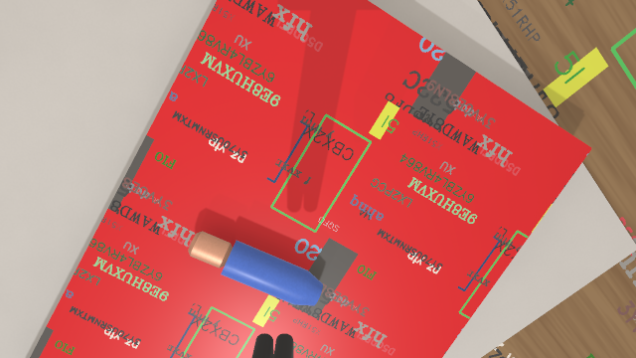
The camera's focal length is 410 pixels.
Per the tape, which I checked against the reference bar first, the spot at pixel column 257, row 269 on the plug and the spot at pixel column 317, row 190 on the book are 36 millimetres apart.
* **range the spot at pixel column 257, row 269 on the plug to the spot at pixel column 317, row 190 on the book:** 36 millimetres
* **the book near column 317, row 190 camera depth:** 155 millimetres
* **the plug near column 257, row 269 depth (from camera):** 146 millimetres
